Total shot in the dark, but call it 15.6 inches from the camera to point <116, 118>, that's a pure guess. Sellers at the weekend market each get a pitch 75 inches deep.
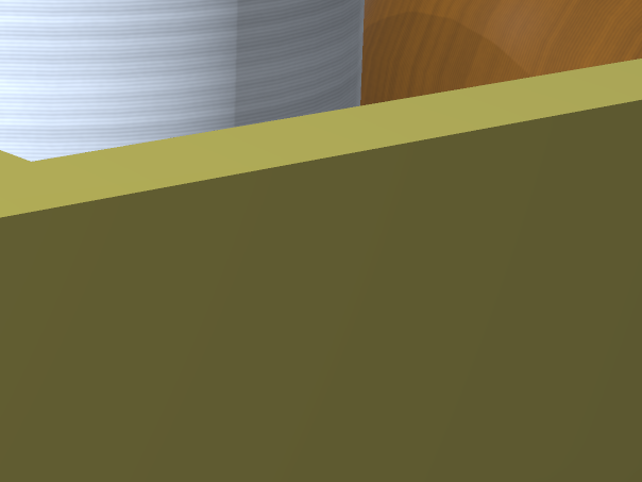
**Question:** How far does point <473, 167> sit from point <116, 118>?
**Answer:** 2.4 inches.

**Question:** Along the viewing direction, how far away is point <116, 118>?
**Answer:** 11 inches.

